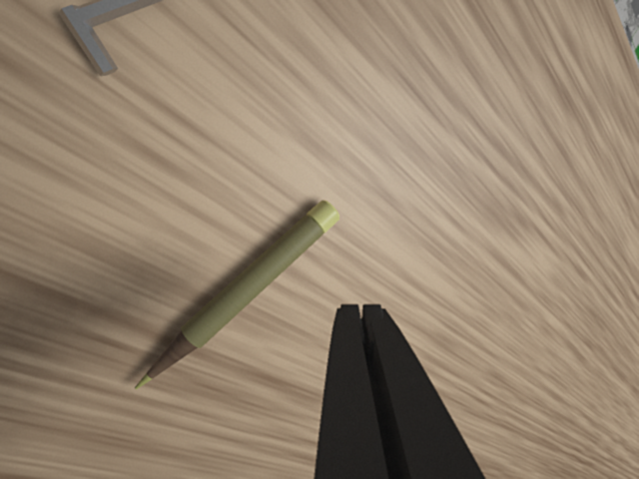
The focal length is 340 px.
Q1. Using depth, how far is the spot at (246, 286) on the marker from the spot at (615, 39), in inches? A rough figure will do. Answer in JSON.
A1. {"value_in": 12}

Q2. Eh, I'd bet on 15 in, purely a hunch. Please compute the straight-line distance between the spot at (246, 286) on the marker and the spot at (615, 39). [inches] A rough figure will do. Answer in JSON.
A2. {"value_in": 12}

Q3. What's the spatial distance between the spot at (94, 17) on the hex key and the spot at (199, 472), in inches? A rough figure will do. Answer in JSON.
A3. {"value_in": 9}

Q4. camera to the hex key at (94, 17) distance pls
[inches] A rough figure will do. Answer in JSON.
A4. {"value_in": 5}

